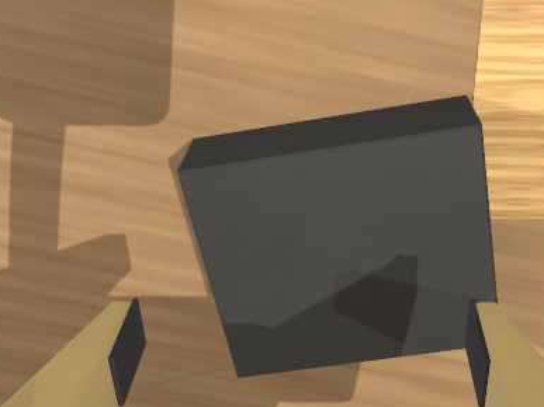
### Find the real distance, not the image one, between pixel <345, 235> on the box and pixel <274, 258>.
2.2 cm

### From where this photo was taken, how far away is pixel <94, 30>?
20 cm

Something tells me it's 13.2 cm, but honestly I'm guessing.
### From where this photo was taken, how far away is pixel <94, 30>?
20 cm

